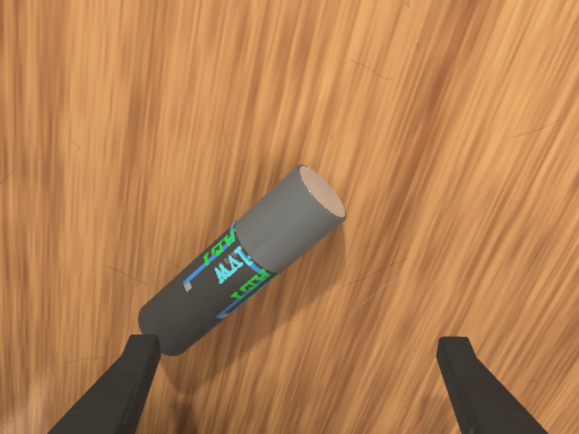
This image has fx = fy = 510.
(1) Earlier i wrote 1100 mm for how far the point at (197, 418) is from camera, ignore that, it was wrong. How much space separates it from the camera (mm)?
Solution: 181 mm
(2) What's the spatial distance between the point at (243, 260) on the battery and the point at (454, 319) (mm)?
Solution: 70 mm
